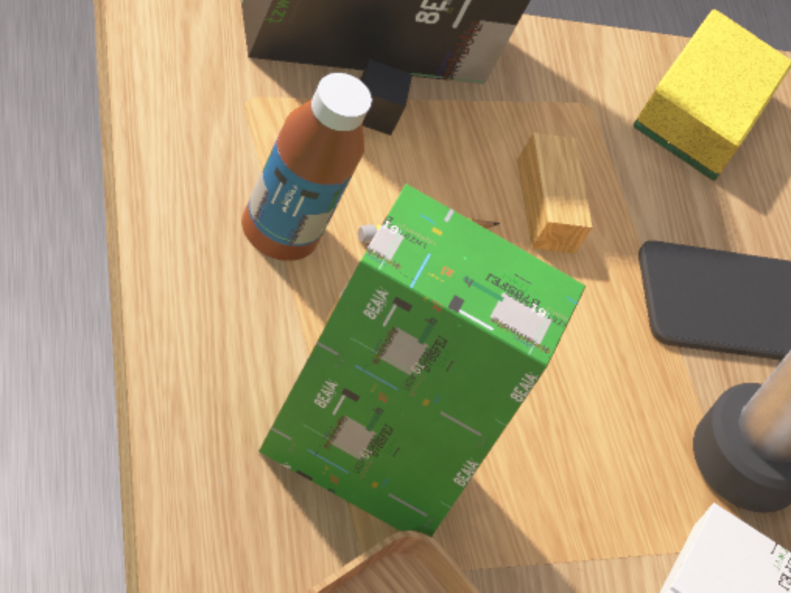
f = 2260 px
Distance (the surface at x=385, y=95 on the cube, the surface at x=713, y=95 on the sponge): 0.23 metres
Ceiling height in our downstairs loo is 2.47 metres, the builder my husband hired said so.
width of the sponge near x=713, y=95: 0.06 metres
